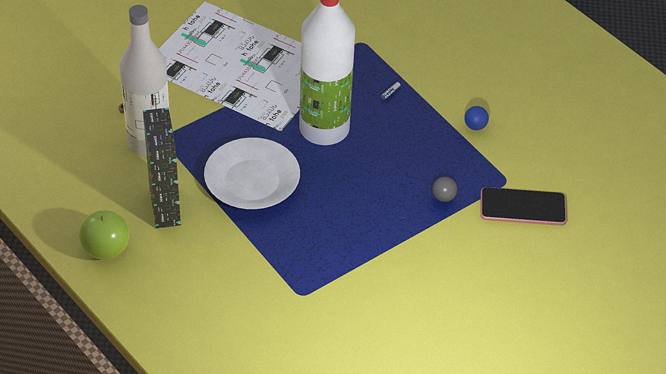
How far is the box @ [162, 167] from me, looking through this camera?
2.42 m
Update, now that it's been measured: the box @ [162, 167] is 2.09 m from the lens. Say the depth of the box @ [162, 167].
2.09 m
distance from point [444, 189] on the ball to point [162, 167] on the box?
0.41 m
